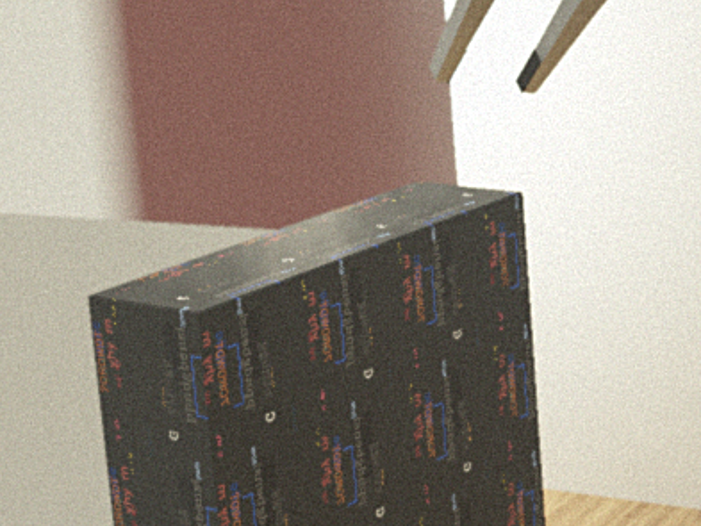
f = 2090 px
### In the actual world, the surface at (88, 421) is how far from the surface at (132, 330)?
That's roughly 382.7 cm.

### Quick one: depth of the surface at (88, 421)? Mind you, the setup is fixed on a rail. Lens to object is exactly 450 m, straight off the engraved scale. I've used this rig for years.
450 m can't be right. It looks like about 452.5 cm.

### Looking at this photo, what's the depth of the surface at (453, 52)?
Around 95.1 cm.

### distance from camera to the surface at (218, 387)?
73.1 cm from the camera.

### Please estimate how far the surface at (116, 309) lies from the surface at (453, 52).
I get 26.8 cm.

